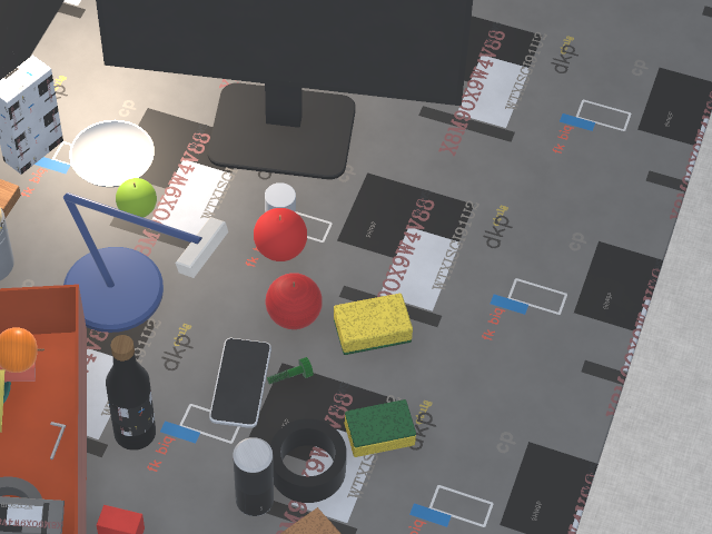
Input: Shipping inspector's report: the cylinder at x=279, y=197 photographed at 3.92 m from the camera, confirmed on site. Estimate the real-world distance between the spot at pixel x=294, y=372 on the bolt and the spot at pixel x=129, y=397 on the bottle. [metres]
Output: 0.39 m.
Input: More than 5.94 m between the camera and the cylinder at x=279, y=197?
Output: Nope.
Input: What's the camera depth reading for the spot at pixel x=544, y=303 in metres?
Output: 3.84 m.
